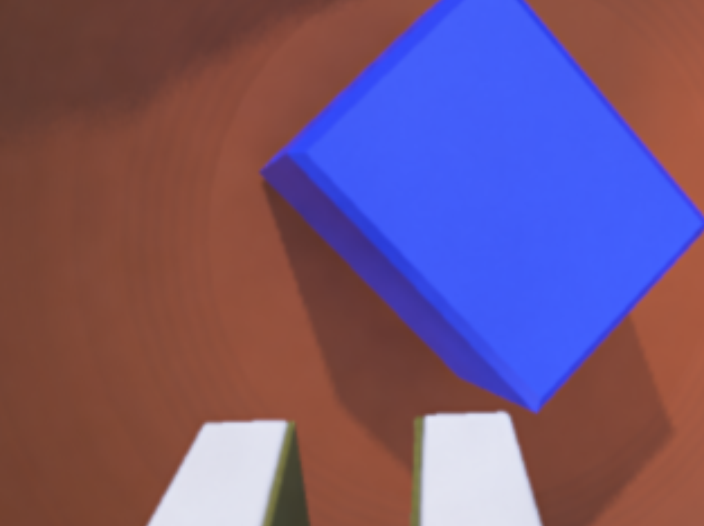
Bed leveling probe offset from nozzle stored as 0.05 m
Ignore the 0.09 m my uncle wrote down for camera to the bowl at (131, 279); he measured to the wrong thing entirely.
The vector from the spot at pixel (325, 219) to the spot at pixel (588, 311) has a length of 0.03 m.
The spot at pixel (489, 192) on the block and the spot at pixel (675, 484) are 0.06 m apart.
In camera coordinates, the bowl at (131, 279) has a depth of 0.12 m.
